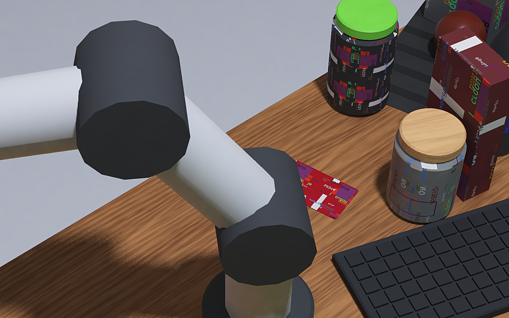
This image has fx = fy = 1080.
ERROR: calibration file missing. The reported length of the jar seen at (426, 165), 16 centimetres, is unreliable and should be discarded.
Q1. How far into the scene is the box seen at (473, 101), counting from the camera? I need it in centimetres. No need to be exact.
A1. 115 centimetres

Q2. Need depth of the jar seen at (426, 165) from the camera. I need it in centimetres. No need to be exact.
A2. 115 centimetres

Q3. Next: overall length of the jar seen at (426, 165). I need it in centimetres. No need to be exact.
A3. 13 centimetres

